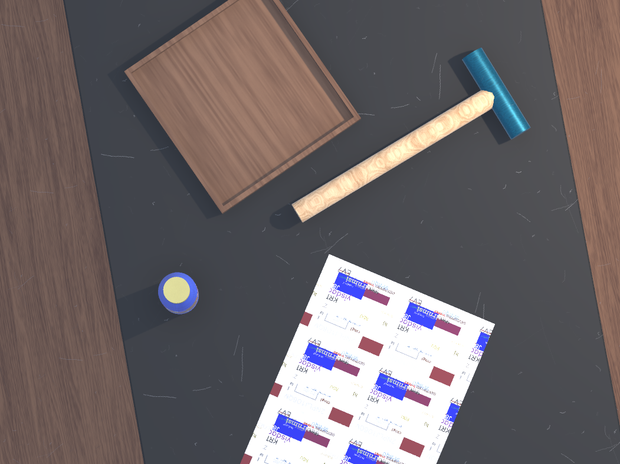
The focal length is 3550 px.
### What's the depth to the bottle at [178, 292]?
It's 4.04 m away.

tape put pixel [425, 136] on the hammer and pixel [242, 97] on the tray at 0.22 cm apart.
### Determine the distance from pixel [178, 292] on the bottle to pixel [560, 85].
0.97 m or so.

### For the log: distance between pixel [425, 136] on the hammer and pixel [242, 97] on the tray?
0.22 cm can't be right. It looks like about 0.22 m.

